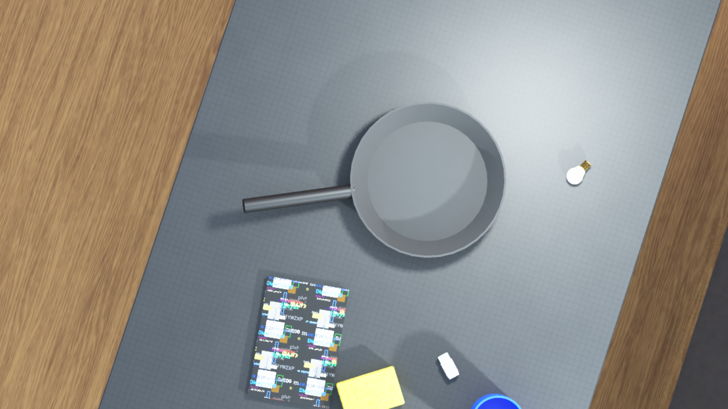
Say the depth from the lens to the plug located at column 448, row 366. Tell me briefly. 3.7 m from the camera.
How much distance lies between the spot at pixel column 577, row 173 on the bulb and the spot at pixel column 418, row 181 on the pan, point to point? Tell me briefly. Around 0.25 m.
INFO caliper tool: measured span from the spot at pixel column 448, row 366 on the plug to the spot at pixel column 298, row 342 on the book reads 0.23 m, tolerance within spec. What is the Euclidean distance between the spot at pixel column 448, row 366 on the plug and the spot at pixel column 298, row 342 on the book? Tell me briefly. I get 0.23 m.
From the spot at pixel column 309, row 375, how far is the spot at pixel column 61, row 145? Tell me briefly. I get 1.09 m.
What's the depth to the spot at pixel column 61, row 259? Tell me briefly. Depth: 4.52 m.
